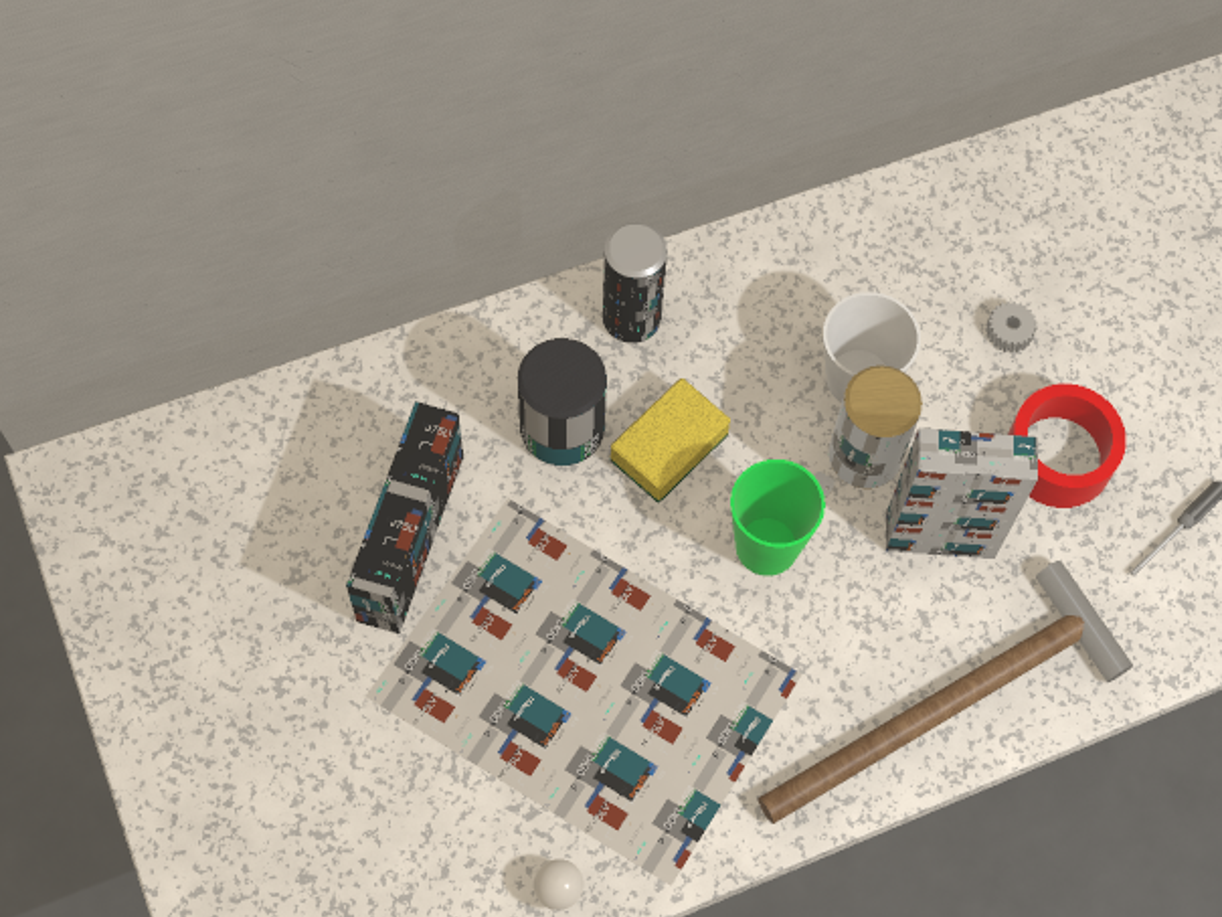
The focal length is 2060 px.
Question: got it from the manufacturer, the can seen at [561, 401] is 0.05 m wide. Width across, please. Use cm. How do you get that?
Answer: True span = 5.0 cm (your figure)
No estimate is needed, so the answer is 5.0 cm.
